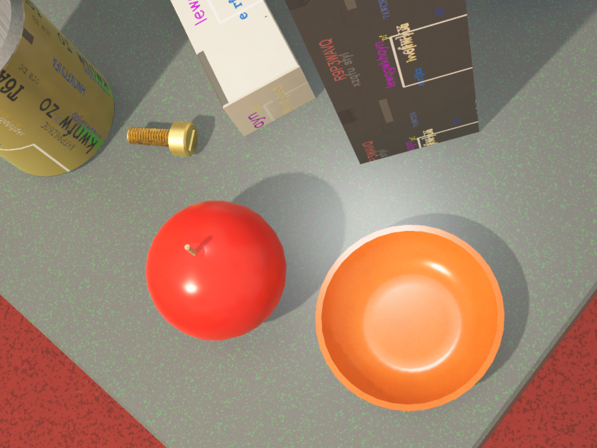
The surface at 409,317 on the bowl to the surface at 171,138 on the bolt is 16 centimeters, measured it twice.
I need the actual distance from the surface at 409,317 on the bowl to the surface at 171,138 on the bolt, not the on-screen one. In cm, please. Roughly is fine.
16
